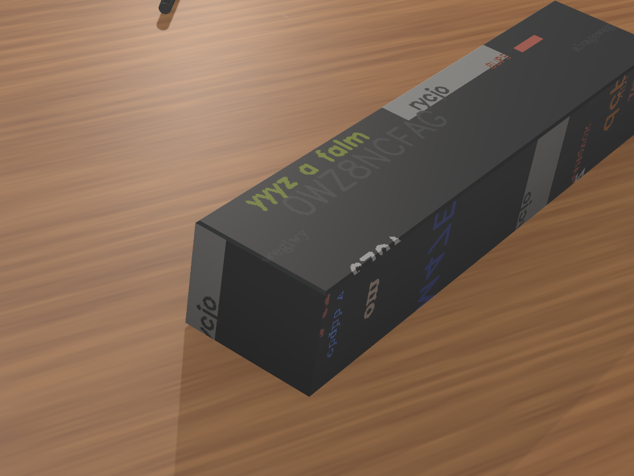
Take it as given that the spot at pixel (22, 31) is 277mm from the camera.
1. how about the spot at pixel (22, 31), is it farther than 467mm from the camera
No
